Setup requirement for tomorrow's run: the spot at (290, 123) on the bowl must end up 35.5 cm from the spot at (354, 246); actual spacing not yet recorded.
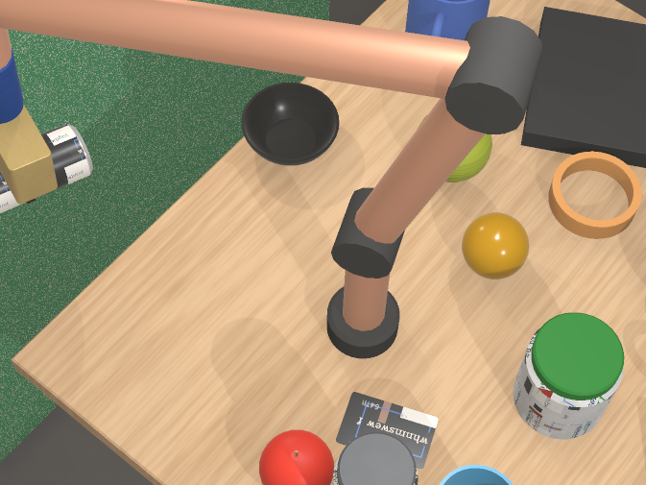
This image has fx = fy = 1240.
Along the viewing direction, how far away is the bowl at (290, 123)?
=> 132.9 cm
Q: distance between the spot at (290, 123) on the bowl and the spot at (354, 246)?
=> 33.9 cm
